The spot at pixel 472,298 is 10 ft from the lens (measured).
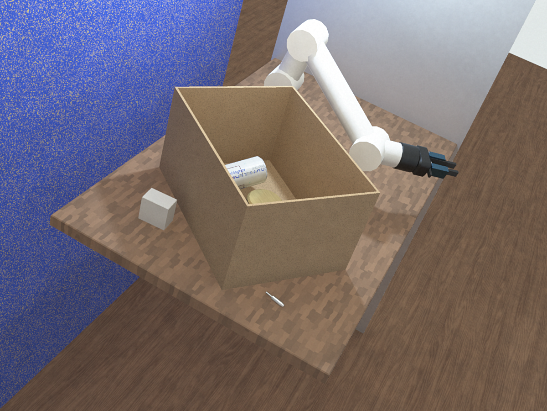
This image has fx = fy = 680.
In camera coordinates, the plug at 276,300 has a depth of 5 ft.
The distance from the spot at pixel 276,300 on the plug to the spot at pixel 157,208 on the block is 1 ft.
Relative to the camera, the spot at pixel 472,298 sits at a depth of 10 ft.
